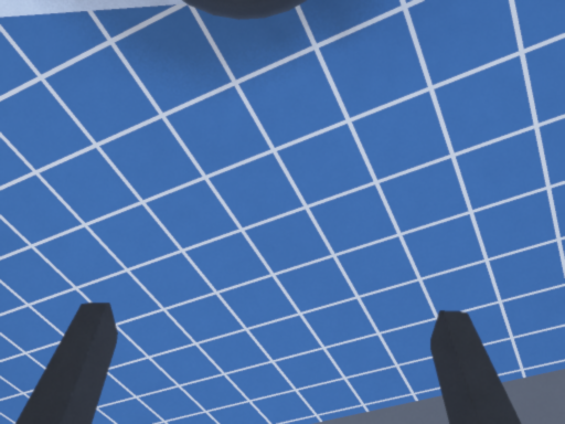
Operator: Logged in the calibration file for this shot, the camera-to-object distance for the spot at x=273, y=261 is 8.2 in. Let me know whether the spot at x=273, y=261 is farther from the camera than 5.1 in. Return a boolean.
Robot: true
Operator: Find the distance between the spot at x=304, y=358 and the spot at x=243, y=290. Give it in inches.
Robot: 2.1 in
